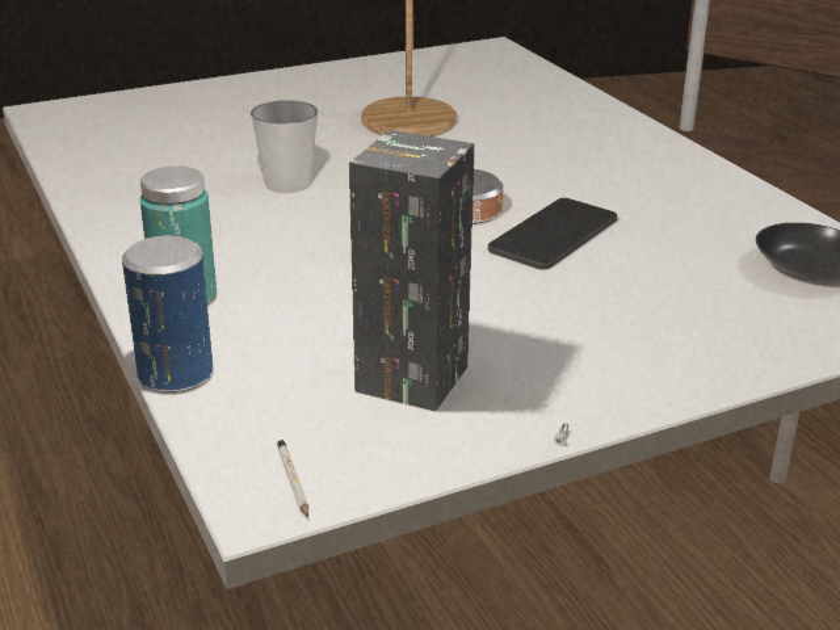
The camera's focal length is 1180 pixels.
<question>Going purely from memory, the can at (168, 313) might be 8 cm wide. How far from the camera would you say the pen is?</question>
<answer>About 90.3 cm</answer>
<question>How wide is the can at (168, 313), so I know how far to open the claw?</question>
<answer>About 6.4 cm</answer>
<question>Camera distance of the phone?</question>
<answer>About 127.1 cm</answer>
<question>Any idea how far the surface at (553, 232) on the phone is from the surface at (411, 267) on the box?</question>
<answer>About 37.5 cm</answer>
